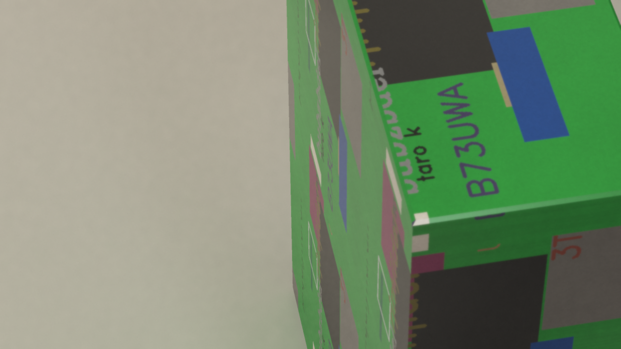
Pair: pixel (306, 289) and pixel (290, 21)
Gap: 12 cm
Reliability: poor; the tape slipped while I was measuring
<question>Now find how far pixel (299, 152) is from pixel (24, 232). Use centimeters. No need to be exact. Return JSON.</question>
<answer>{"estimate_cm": 13}</answer>
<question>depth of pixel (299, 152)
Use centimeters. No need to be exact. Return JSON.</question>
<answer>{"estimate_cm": 64}</answer>
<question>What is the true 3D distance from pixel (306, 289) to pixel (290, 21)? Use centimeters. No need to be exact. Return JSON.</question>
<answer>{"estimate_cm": 10}</answer>
